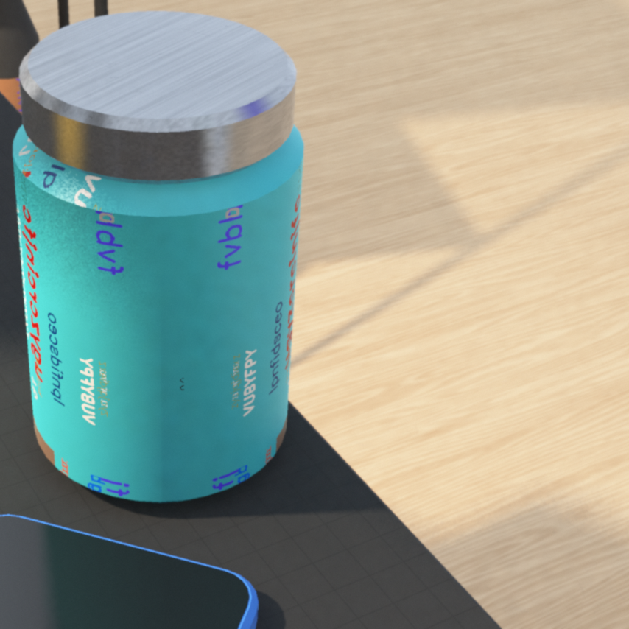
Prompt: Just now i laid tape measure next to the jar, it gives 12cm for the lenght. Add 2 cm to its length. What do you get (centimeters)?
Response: 14 cm.

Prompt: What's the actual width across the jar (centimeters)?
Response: About 6.5 cm.

